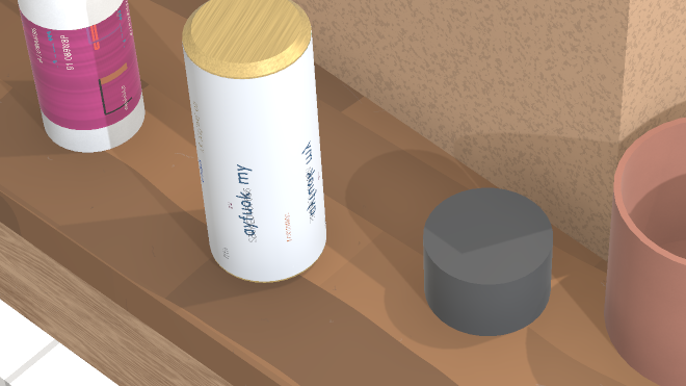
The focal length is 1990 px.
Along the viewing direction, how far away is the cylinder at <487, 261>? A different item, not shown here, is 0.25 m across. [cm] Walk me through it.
Real size ~ 5.5 cm
Edge pixels: (424, 262), (551, 262)
Size in pixels = 551 - 424 = 127 px
Depth = focal length * real size / size in pixels = 1990 * 5.5 / 127 = 86.2 cm
